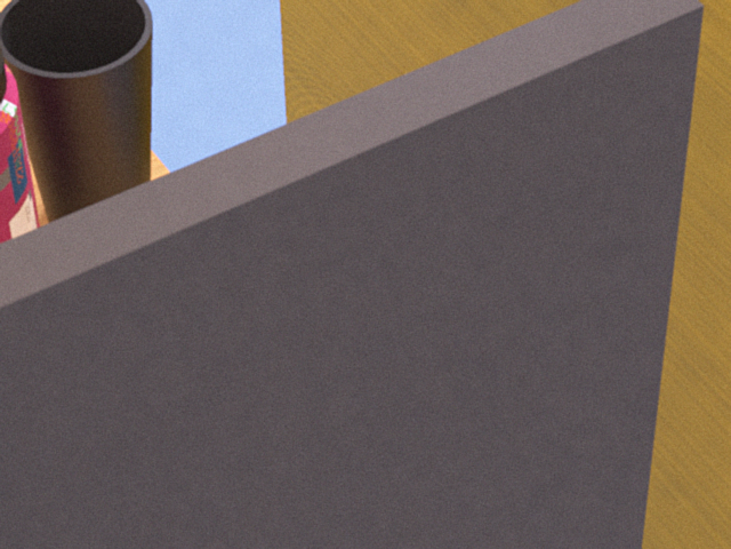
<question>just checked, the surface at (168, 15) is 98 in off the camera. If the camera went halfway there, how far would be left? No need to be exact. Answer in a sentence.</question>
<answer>It works out to 49 in.</answer>
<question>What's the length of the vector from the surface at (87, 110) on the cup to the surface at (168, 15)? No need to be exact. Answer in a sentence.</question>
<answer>As the crow flies, the surface at (87, 110) on the cup to the surface at (168, 15) is 60 in.</answer>
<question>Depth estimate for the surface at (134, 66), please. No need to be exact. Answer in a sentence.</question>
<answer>Relative to the camera, the surface at (134, 66) sits at a depth of 39 in.</answer>
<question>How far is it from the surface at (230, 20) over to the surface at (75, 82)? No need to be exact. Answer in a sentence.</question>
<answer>The direct distance between the surface at (230, 20) and the surface at (75, 82) works out to 60 in.</answer>
